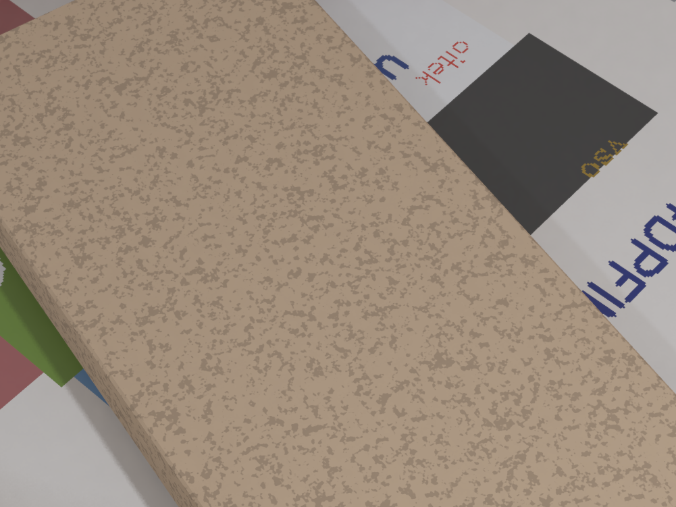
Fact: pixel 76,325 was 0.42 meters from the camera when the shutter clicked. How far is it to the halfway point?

0.21 meters

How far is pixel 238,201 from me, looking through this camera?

0.441 meters

